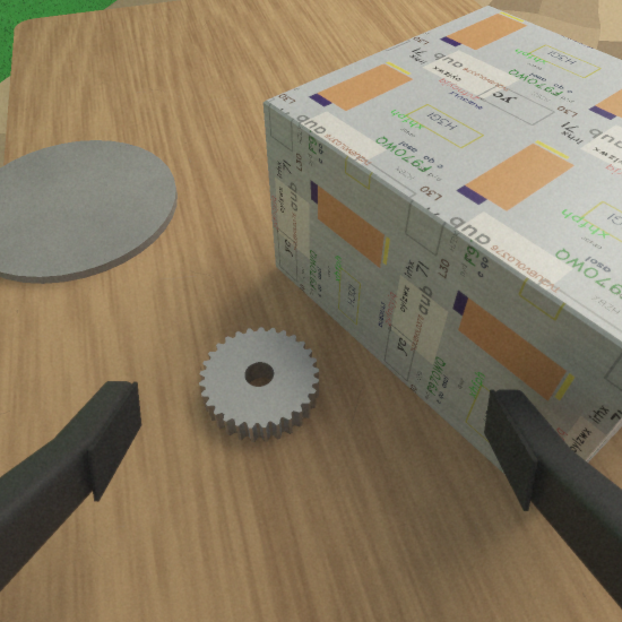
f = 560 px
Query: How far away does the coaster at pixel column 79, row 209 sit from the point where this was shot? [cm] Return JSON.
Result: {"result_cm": 25.3}
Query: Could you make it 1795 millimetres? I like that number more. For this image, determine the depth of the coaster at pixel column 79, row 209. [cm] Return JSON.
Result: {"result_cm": 25.3}
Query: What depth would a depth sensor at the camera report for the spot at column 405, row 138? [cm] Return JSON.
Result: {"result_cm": 16.3}
